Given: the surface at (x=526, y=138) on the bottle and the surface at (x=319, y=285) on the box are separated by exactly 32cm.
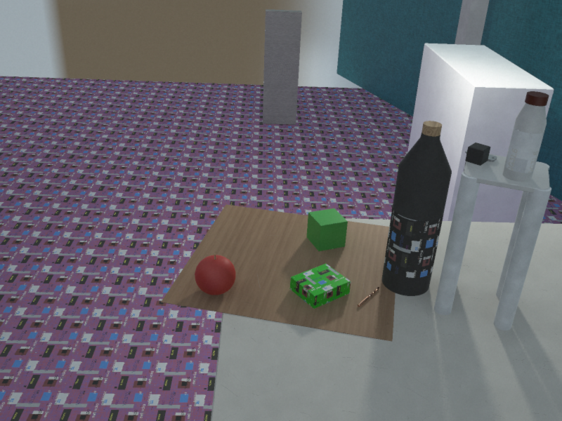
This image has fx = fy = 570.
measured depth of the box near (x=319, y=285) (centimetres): 78
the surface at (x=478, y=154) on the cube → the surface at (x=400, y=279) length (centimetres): 20.4
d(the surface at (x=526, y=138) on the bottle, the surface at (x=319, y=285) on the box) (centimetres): 32
